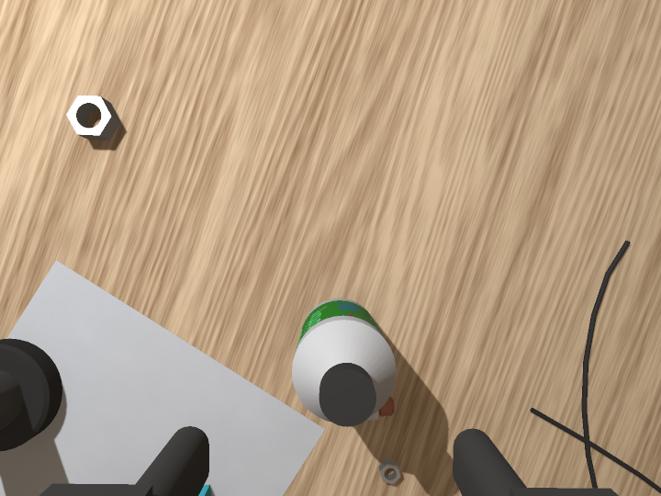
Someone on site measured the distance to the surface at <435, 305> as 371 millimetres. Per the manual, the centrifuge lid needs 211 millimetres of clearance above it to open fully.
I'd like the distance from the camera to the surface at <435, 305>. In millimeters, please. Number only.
371
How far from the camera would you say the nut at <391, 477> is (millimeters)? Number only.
368
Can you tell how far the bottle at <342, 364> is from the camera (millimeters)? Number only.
232
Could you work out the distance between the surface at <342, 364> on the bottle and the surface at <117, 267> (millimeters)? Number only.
239
